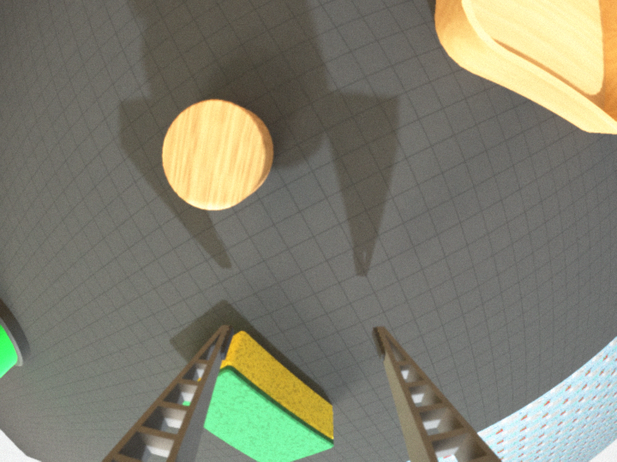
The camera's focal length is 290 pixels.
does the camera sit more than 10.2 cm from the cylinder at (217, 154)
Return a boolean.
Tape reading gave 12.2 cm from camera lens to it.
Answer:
true
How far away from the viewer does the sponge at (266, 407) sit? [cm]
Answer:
14.6
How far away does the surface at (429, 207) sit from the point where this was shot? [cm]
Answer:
14.9
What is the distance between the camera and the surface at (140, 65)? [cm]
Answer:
13
